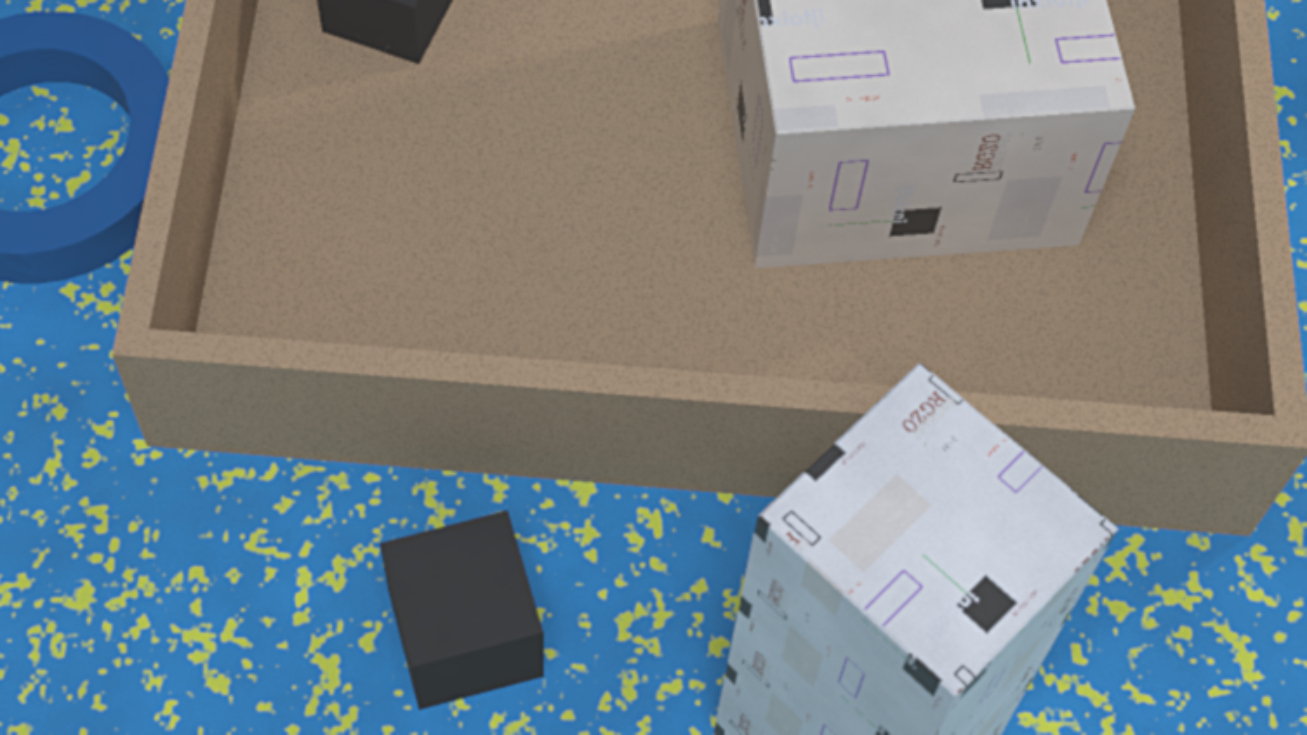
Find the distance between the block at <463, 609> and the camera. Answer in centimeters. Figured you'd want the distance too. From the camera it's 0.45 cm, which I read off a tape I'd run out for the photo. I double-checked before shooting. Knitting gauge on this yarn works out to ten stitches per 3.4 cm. Roughly 72.8 cm. The 0.45 cm figure must have the wrong number or unit.
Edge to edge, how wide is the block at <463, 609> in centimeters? Approx. 4.6 cm.
